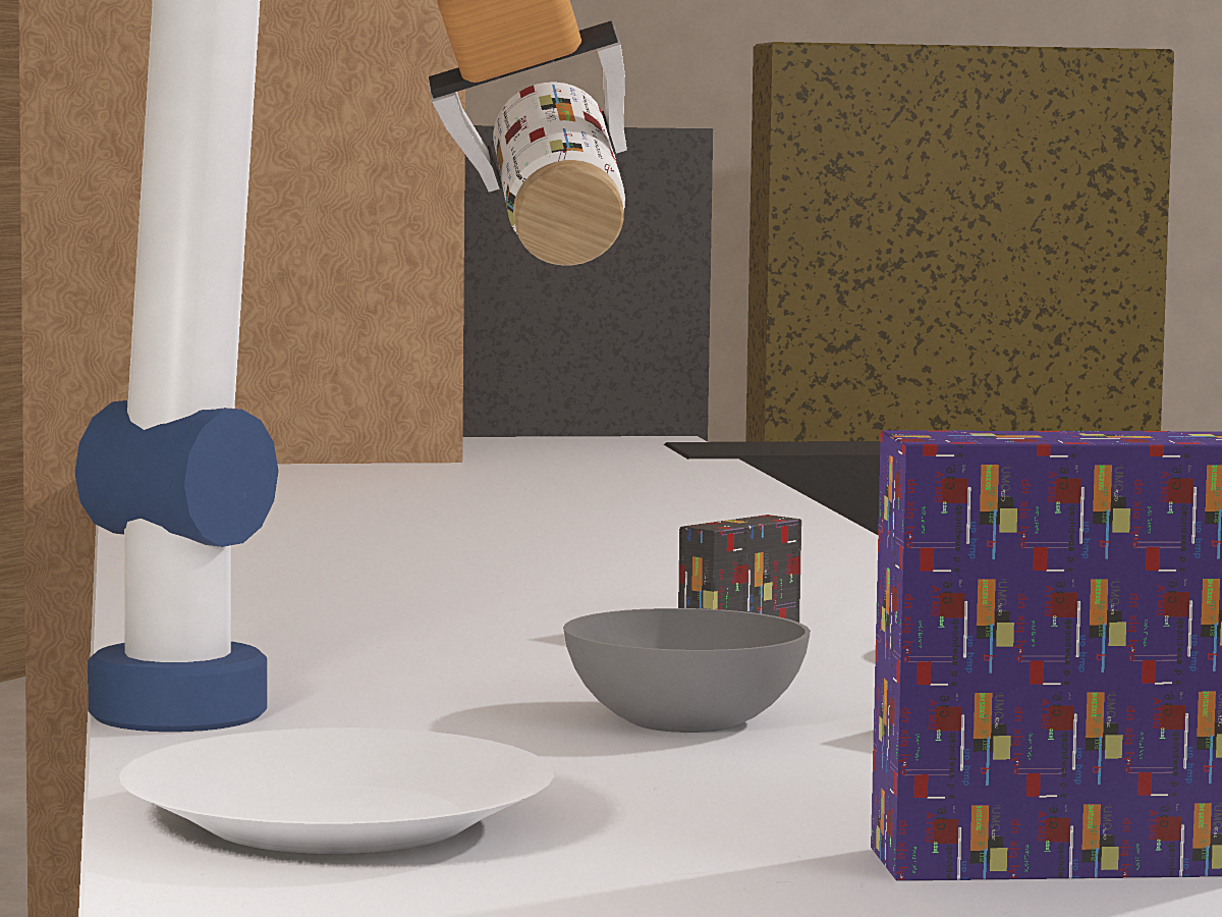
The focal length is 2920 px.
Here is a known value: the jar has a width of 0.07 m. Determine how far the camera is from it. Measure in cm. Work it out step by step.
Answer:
Real size = 7.0 cm, as given
Edges: (502, 185), (615, 162)
Apparent size = sqrt((615 - 502)**2 + (185 - 162)**2) = 115 px
Depth = focal length * real size / apparent size = 2920 * 7.0 / 115 = 177.7 cm
